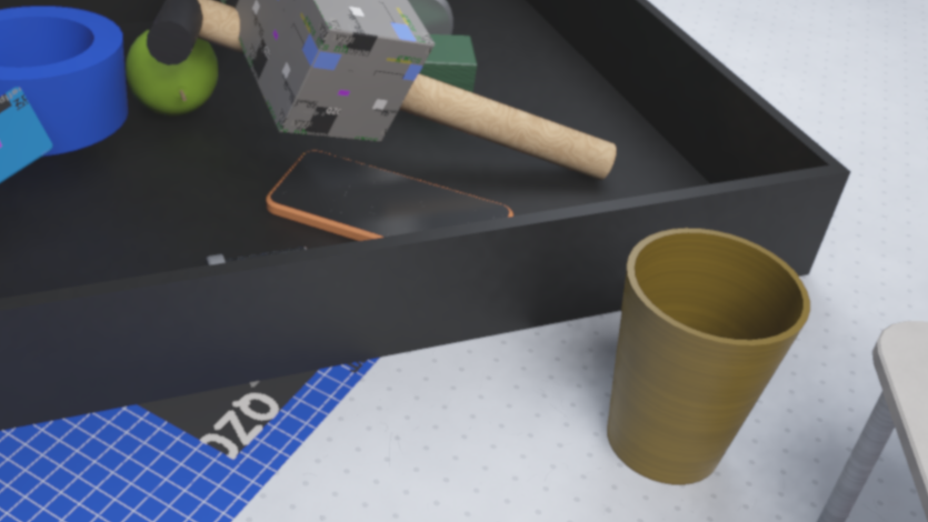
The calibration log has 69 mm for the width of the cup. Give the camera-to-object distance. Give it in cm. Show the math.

Actual span = 6.9 cm, as given
Edges: (621, 312), (760, 397)
Span in pixels = sqrt((760 - 621)**2 + (397 - 312)**2) = 163 px
Focal length ~ 1130 px
Distance from the camera = focal length * actual span / span in pixels = 1130 * 6.9 / 163 = 47.8 cm
